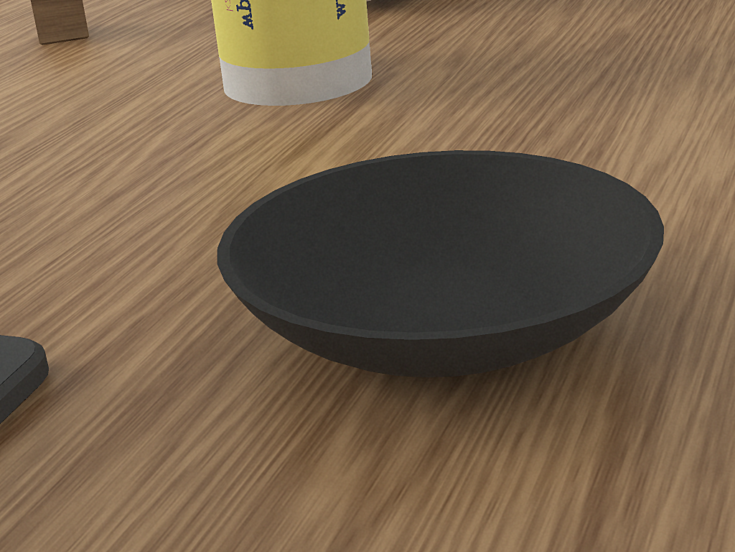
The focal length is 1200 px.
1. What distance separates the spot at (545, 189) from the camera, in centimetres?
32 centimeters.
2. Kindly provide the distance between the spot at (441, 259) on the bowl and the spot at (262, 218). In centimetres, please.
5 centimeters.
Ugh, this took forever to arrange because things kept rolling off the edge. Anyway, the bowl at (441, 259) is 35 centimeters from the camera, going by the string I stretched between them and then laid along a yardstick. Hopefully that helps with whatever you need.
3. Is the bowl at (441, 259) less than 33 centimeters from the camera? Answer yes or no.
No.
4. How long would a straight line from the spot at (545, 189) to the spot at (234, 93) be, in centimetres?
21 centimeters.
